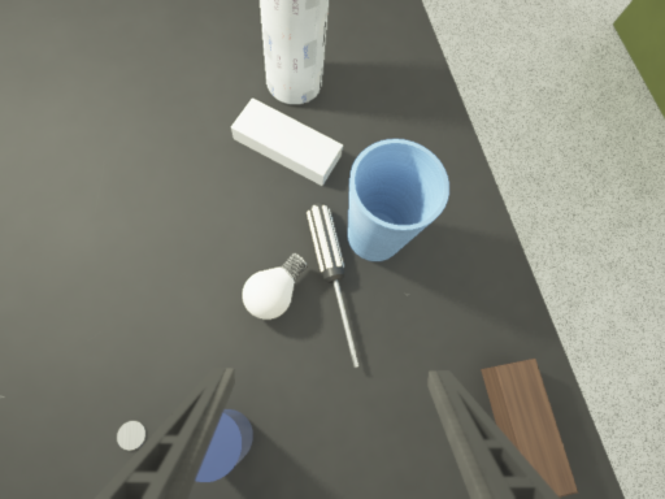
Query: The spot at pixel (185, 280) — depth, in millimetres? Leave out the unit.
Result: 387
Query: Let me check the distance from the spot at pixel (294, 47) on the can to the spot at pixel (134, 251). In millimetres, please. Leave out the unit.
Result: 213
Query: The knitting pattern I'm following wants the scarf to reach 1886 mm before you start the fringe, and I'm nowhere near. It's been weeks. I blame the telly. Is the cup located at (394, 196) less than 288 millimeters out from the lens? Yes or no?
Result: no
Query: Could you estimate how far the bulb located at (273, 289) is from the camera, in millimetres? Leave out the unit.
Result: 353
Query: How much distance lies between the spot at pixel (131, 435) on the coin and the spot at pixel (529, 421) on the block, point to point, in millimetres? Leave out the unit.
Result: 293
